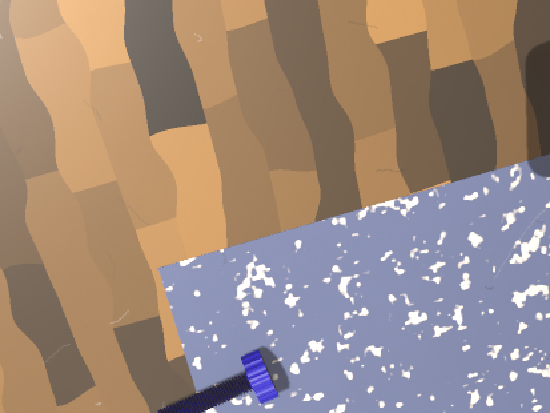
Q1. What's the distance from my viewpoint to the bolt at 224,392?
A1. 235mm

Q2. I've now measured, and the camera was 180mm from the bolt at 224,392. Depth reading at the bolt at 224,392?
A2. 180mm

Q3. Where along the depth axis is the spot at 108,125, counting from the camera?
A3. 168mm

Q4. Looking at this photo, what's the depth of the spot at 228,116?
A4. 172mm

